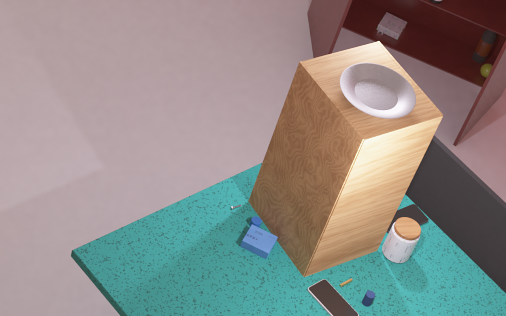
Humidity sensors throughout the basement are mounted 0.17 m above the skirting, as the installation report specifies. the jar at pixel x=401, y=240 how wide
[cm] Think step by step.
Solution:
Distance from the camera ~ 394.2 cm
Edges: (388, 233), (414, 246)
Size in pixels = sqrt((414 - 388)**2 + (246 - 233)**2) = 29 px
Focal length ~ 1330 px
True size = distance from the camera * size in pixels / focal length = 394.2 * 29 / 1330 = 8.6 cm
